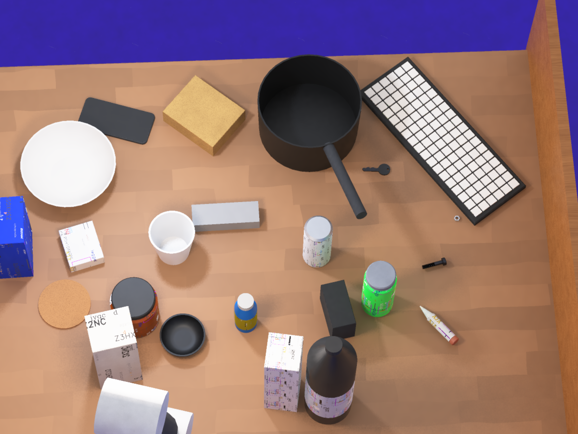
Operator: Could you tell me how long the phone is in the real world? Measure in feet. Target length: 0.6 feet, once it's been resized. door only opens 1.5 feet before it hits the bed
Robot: 0.5
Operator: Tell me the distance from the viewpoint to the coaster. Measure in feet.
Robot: 12.3
